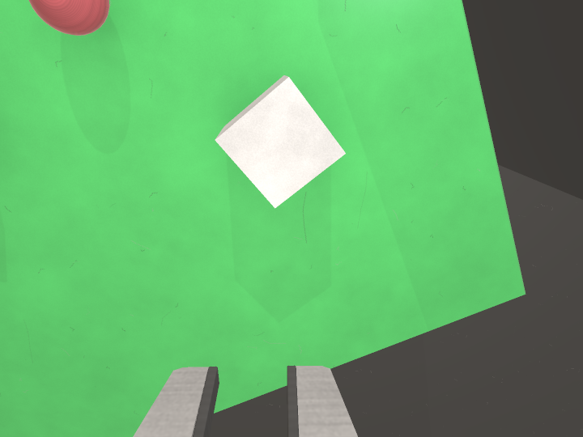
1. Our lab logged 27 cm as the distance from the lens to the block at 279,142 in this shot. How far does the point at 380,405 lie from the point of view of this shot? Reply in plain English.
174 cm from the camera.
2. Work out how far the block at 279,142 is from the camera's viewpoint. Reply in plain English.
From what you told me, 27 cm.
